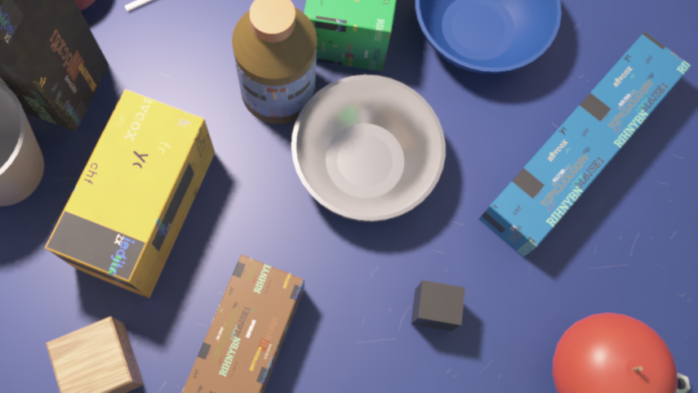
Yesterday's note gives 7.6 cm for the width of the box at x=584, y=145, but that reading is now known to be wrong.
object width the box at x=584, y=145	4.2 cm
